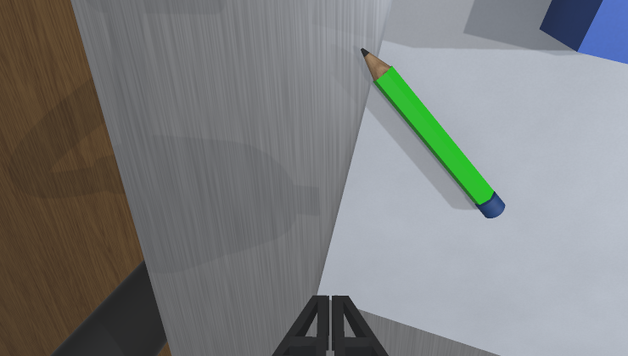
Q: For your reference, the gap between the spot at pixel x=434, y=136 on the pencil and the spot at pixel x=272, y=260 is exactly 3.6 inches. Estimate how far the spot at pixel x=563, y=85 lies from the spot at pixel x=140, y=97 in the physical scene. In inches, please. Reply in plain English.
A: Straight-line distance, the spot at pixel x=140, y=97 to the spot at pixel x=563, y=85: 5.7 inches.
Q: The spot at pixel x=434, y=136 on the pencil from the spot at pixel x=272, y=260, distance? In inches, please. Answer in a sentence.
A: Between the spot at pixel x=434, y=136 on the pencil and the spot at pixel x=272, y=260, the distance is 3.6 inches.
